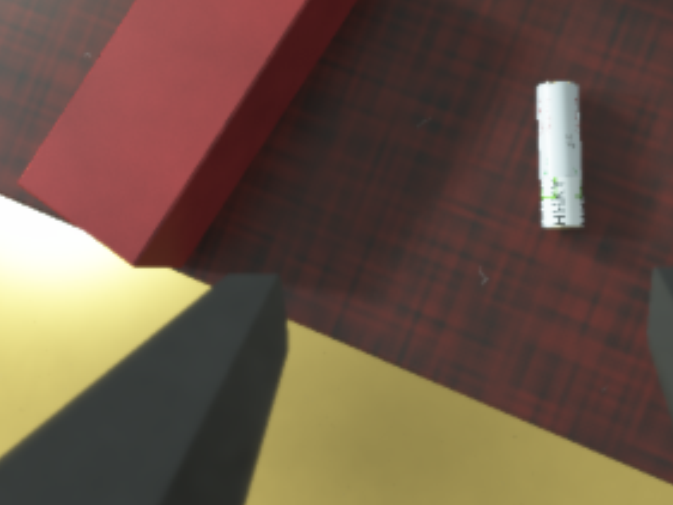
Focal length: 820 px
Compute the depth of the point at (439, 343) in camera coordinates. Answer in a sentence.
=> Measured from the camera, the point at (439, 343) is 0.295m away.
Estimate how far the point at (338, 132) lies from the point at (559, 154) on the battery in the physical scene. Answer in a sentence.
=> As the crow flies, the point at (559, 154) on the battery to the point at (338, 132) is 0.083m.
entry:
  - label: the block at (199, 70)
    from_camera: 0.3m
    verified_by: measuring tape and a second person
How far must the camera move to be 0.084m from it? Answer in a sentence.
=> That comes to 0.216m.
